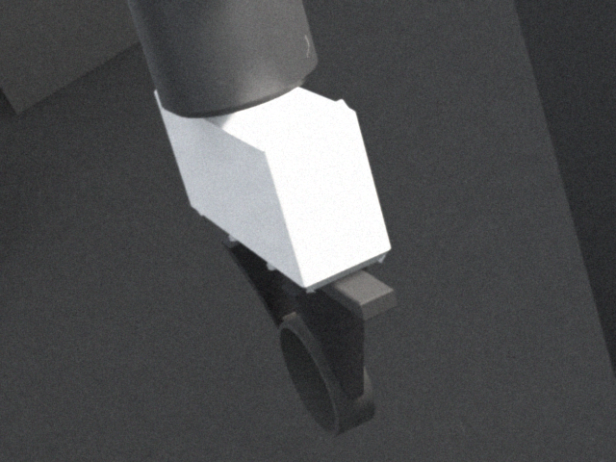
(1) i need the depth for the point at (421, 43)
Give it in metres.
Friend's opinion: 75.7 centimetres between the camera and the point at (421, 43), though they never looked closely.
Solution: 2.425 m
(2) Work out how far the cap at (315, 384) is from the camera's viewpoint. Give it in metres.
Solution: 0.46 m
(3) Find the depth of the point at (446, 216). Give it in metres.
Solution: 2.039 m
